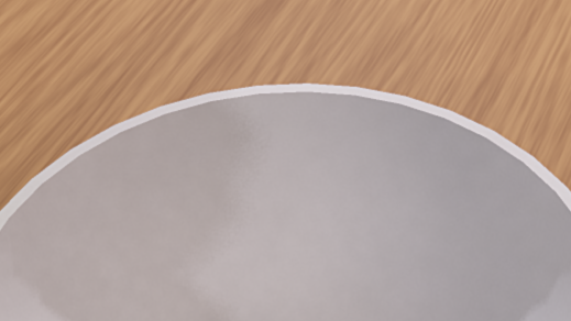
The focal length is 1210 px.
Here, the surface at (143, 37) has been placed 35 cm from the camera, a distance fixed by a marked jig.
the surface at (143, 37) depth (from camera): 35 cm
